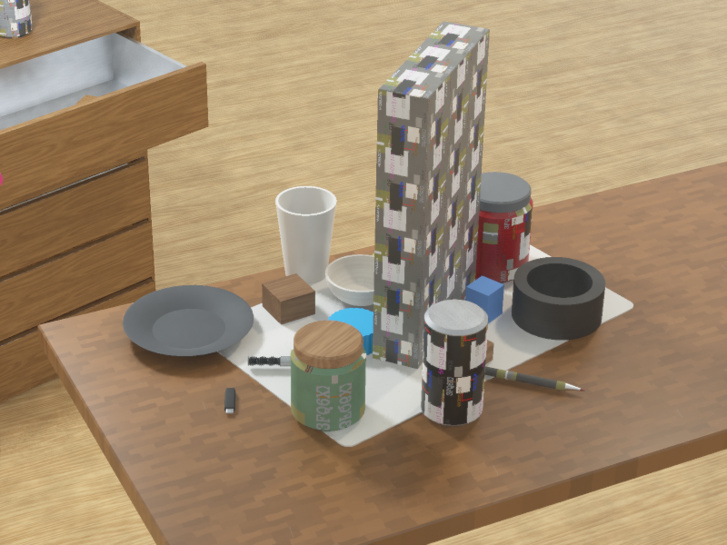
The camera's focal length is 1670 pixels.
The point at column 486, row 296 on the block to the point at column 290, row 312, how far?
Around 0.23 m.
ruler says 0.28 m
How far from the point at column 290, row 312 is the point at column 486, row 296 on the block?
0.28 m.
